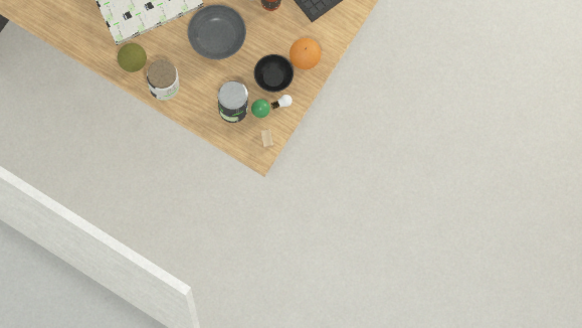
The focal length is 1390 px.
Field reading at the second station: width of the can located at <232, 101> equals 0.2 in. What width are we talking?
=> That 0.2 in doesn't fit this picture. I'd estimate 0.2 feet.
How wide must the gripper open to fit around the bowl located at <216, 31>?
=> About 0.4 feet.
